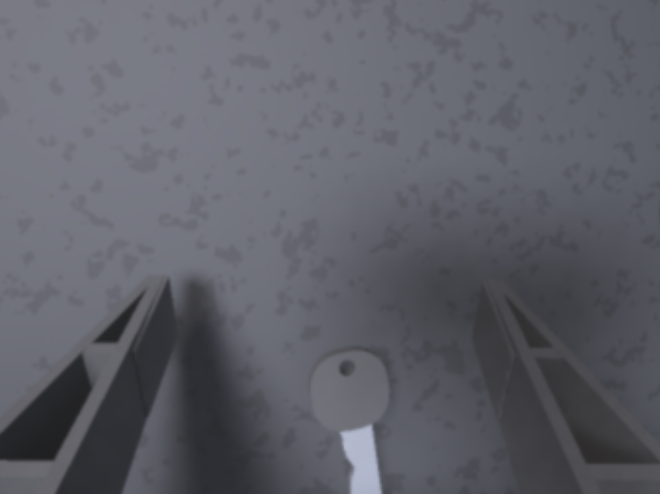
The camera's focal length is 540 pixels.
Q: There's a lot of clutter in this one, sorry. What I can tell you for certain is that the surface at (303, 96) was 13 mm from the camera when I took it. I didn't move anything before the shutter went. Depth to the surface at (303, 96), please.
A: Roughly 13 cm. The 13 mm figure must have the wrong number or unit.
